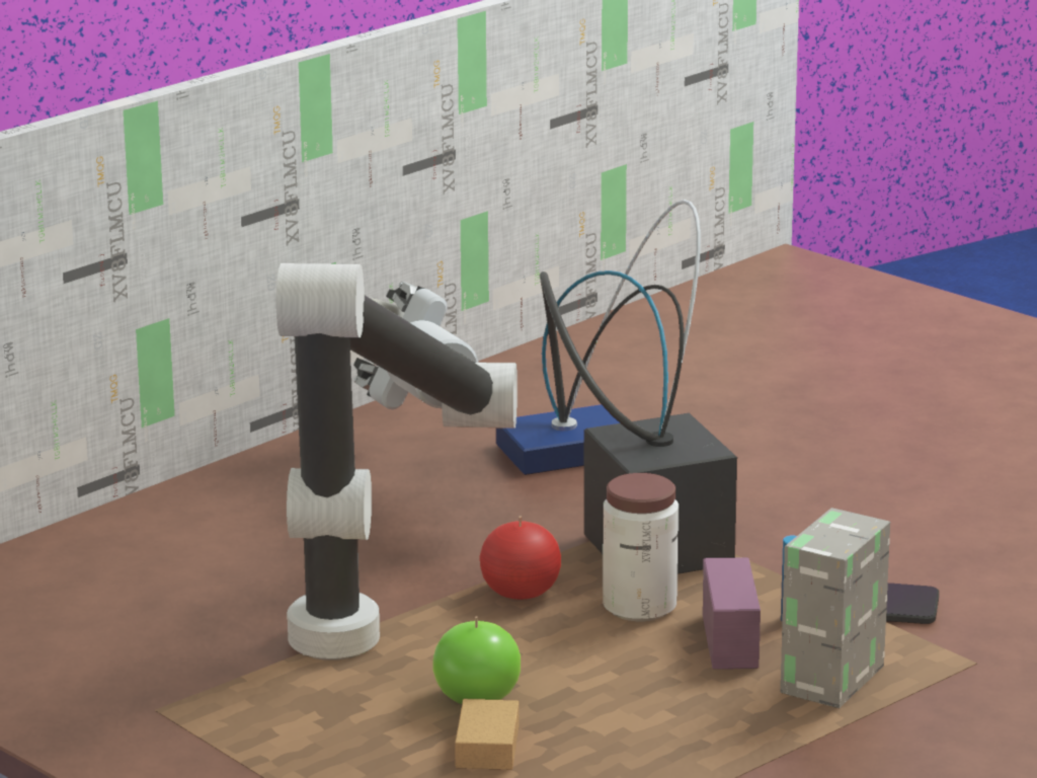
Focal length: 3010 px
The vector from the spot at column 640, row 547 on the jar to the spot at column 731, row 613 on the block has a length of 0.13 m.
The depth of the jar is 2.84 m.
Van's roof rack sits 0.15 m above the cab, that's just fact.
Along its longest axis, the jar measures 0.14 m.
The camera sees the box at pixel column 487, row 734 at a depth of 2.62 m.
